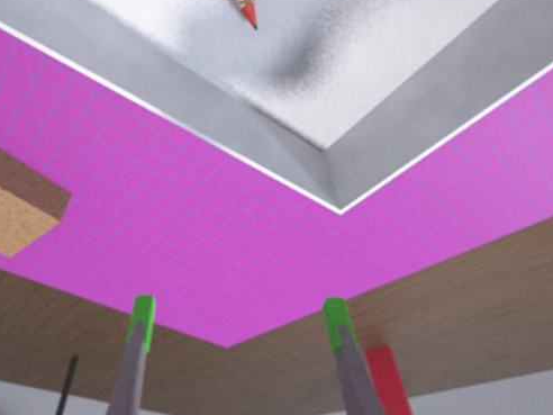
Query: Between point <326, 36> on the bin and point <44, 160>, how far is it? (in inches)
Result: Straight line: 10.3 inches.
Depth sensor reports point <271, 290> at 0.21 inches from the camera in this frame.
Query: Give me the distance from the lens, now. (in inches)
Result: I think there's been a mix-up: it looks like 19.8 inches, not 0.21 inches.
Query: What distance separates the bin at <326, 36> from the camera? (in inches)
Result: Around 9.5 inches.
